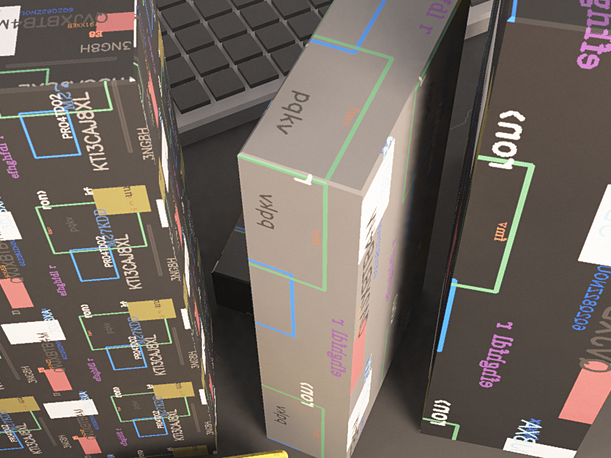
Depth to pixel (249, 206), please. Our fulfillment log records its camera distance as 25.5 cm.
That's 25.5 cm.
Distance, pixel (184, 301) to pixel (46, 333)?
Straight line: 4.5 cm.
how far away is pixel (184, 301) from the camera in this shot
28.3 cm from the camera.
